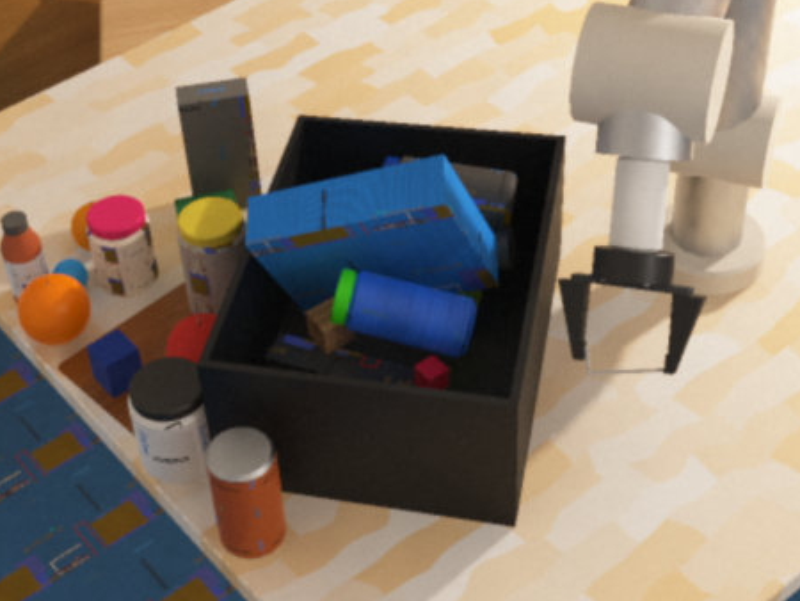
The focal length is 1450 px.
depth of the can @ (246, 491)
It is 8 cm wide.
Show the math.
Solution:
True size ≈ 8.0 cm (given)
Edge pixels: (212, 499), (280, 486)
Size in pixels = √((280 - 212)² + (499 - 486)²) = 69 px
Distance from the camera = focal length · true size / size in pixels = 1450 · 8.0 / 69 = 168.1 cm
